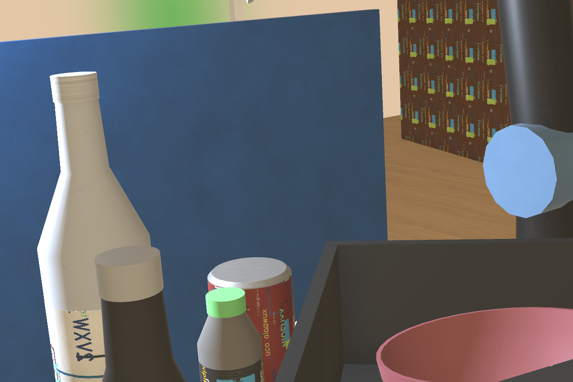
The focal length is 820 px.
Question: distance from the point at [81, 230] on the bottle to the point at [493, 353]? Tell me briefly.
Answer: Straight line: 31 cm.

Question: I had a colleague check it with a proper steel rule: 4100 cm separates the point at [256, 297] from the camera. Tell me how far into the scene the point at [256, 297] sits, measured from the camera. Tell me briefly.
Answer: That 4100 cm doesn't fit this picture. I'd estimate 69 cm.

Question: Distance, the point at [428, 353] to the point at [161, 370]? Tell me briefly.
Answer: ~27 cm

